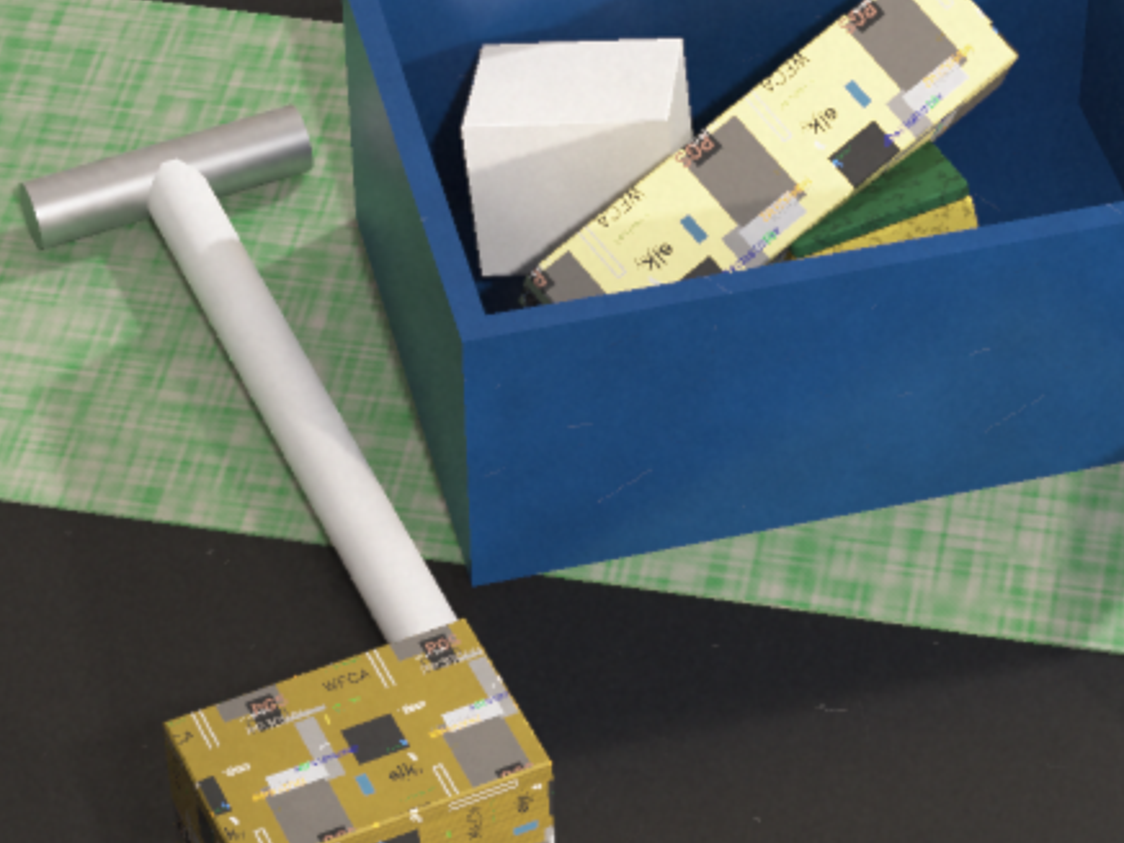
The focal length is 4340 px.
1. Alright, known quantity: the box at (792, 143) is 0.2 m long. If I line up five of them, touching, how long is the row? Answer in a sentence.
Going by the figure you gave, it's 1 m.
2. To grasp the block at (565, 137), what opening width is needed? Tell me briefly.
0.09 m wide.
